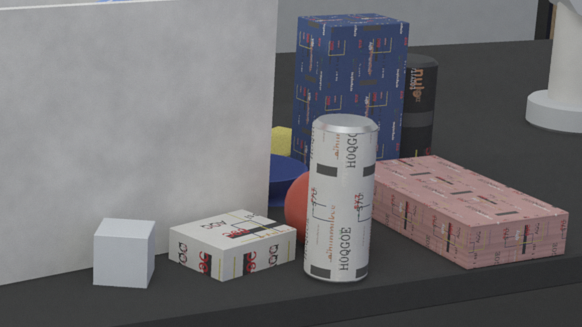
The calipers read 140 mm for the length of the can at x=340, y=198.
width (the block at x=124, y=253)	49 mm
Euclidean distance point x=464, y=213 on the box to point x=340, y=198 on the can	150 mm
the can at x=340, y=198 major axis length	140 mm
